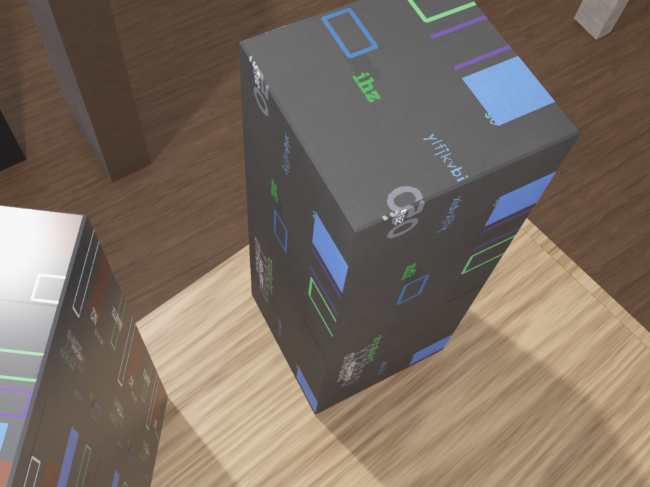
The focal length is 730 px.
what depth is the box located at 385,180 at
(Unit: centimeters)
19.4 centimeters
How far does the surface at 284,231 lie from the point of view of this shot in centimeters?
25.8 centimeters
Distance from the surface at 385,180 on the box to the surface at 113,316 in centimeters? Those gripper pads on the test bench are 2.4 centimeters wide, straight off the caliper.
10 centimeters
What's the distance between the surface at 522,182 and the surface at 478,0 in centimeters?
221.9 centimeters
